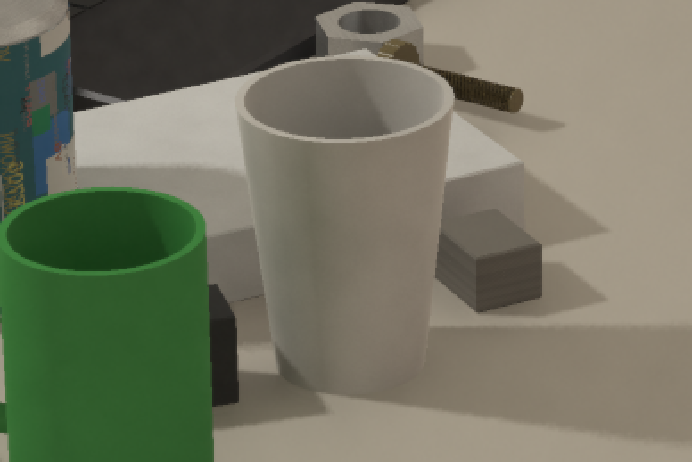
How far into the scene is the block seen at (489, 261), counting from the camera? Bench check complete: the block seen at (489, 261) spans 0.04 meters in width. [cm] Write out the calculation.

Real span ≈ 4.0 cm (from the question)
Endpoints: (437, 260), (541, 260)
Apparent span = 541 - 437 = 104 px
Focal length ≈ 4460 px
Depth = focal length × real span / apparent span = 4460 × 4.0 / 104 = 171.5 cm
